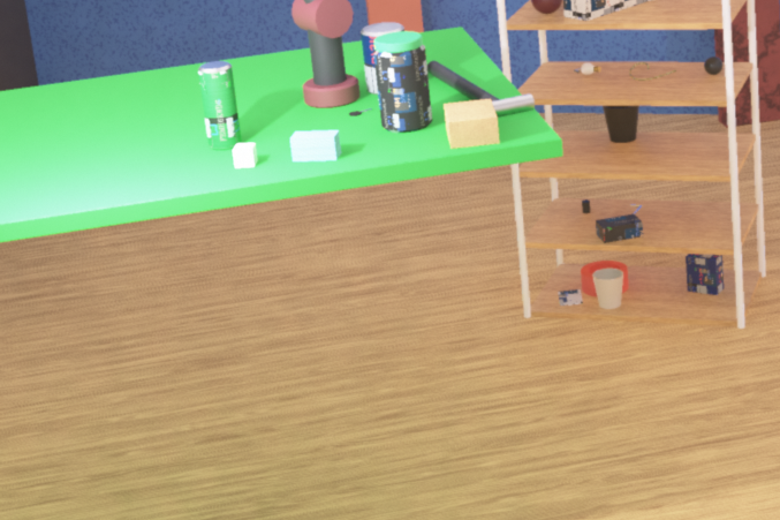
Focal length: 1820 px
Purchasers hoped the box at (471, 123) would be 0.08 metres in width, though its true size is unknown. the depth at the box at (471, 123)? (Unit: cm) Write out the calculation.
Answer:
Actual span ≈ 7.9 cm
Edge pixels: (446, 126), (497, 120)
Span in the image = √((497 - 446)² + (126 - 120)²) = 51 px
Depth = focal length · actual span / span in the image = 1820 · 7.9 / 51 = 281.9 cm
